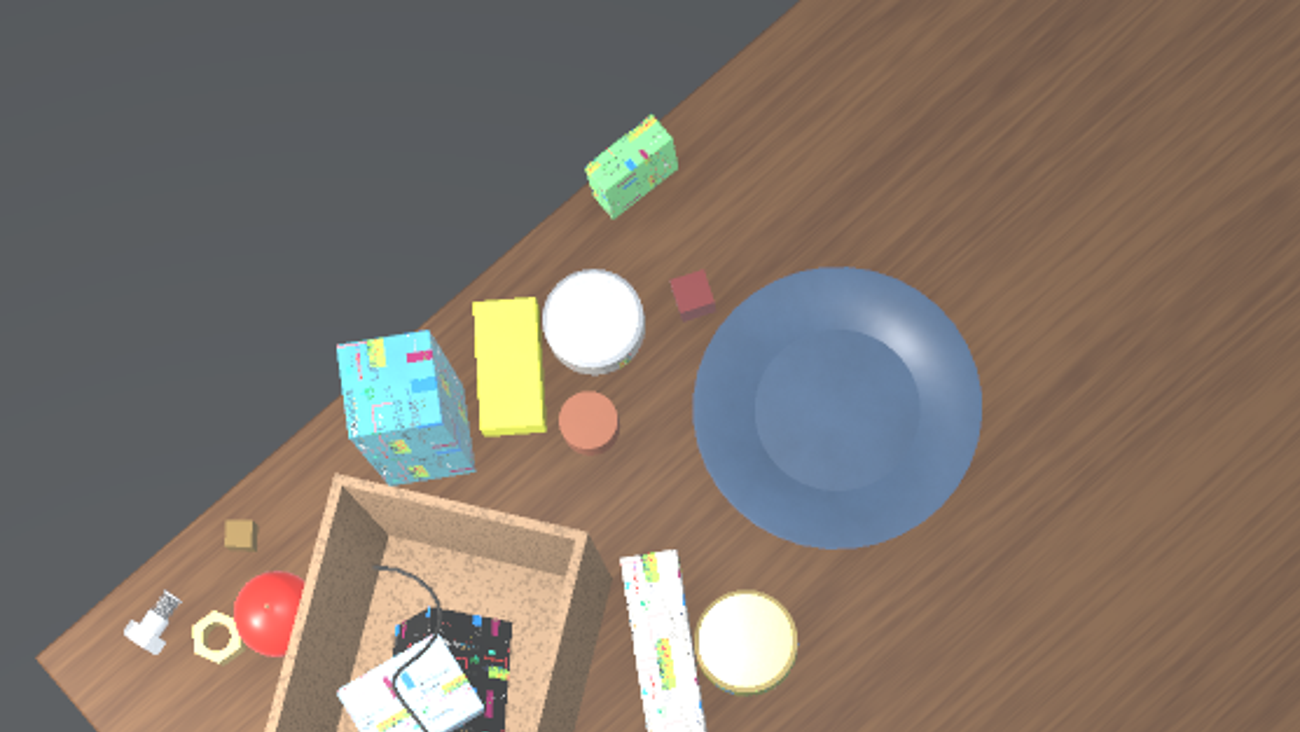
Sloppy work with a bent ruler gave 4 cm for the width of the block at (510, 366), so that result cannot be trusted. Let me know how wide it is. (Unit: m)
about 0.05 m

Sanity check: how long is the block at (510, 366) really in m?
about 0.11 m

